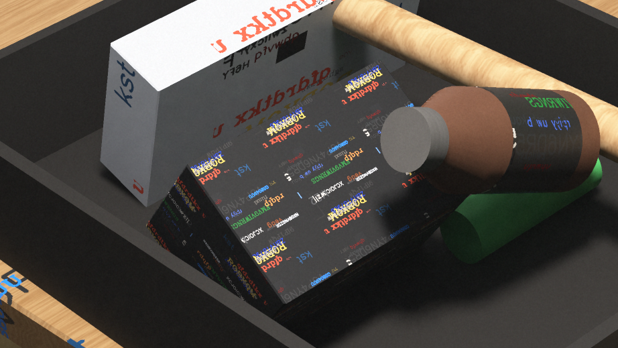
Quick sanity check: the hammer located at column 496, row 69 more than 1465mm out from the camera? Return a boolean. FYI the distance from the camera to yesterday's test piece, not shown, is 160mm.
False
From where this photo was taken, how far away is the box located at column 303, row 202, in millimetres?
1035mm
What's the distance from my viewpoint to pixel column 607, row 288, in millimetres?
1089mm
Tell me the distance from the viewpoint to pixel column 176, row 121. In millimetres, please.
1142mm
